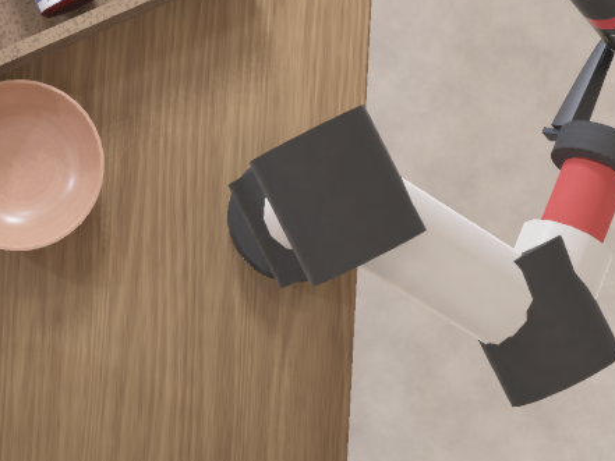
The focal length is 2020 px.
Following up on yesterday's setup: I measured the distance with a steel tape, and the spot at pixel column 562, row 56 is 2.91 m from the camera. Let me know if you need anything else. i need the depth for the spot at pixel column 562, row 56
2.91 m
